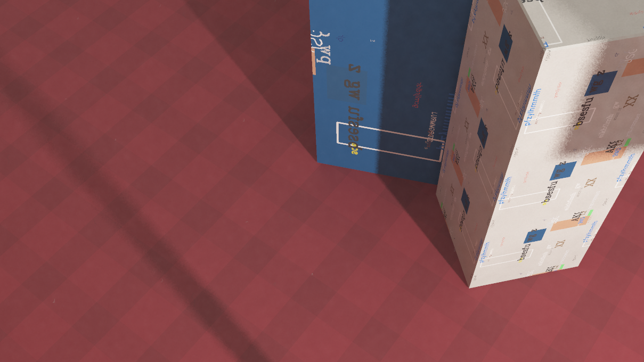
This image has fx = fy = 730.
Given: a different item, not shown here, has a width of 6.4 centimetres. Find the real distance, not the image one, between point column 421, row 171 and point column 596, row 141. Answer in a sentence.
Going straight from point column 421, row 171 to point column 596, row 141 covers 15.5 centimetres.

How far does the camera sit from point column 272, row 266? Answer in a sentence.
The camera sees point column 272, row 266 at a depth of 45.4 centimetres.

